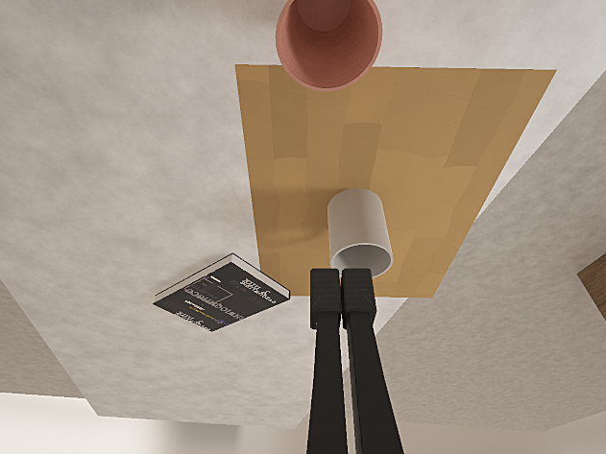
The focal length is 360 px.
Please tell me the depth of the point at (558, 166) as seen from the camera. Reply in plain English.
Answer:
159.2 centimetres, roughly.
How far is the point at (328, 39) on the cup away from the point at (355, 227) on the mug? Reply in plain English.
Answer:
roughly 21.8 centimetres
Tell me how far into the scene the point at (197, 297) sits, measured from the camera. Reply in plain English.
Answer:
Somewhere near 68.5 centimetres.
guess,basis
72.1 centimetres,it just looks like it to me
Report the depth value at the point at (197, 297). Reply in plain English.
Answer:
The point at (197, 297) sits about 68.5 centimetres away.
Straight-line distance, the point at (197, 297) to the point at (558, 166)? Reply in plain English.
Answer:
My estimate is 167.2 centimetres.
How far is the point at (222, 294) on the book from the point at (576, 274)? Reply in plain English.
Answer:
Approximately 241.8 centimetres.
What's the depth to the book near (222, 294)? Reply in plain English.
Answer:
67.7 centimetres or so.
